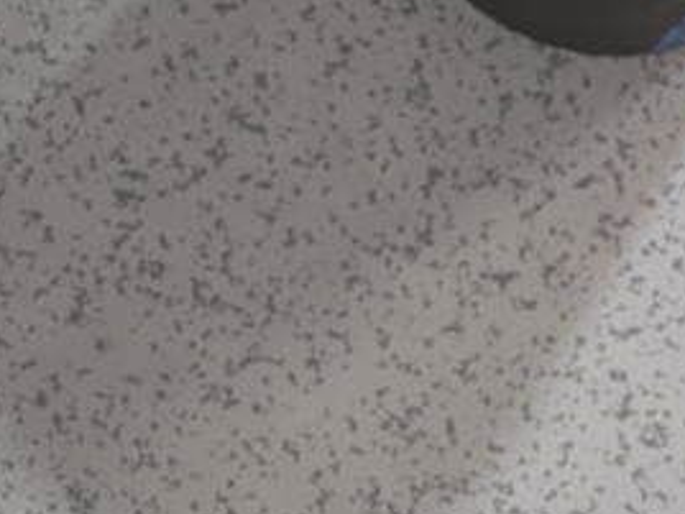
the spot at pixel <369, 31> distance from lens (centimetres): 12.8
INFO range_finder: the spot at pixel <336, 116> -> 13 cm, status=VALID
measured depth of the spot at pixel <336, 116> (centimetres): 13
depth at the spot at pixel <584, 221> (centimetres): 12.7
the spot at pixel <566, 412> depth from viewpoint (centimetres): 12.8
